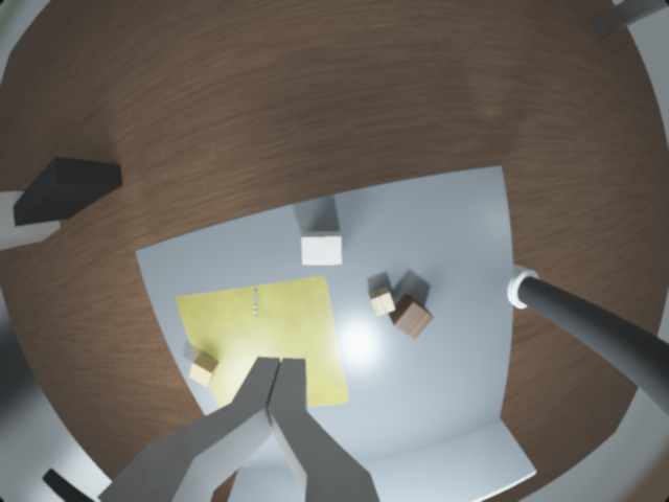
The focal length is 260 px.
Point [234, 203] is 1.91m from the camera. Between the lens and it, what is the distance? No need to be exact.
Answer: 1.91m.
